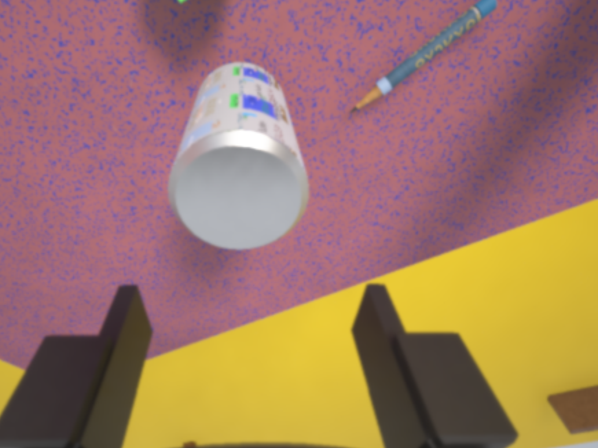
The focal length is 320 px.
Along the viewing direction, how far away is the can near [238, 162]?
0.132 m.

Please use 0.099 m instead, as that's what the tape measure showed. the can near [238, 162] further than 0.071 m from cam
Yes.

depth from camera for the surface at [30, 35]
0.139 m.

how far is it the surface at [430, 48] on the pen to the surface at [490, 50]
0.035 m.

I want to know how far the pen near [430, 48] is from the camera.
0.17 m.

